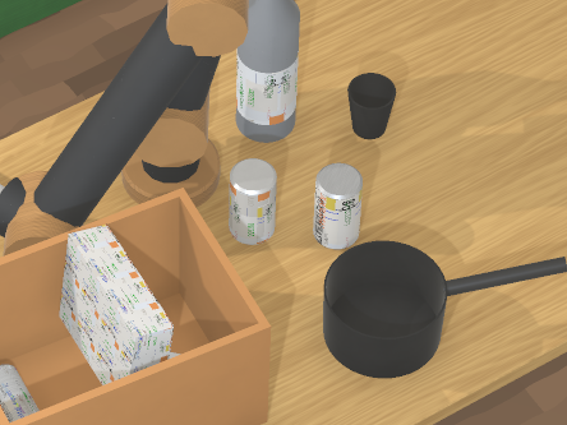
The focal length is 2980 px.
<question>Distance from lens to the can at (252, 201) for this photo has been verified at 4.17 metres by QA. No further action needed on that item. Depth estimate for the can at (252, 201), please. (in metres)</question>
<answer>4.17 metres</answer>
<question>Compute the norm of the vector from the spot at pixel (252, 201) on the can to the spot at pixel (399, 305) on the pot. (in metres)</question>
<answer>0.25 metres</answer>
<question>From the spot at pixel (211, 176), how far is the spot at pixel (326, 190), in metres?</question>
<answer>0.21 metres</answer>
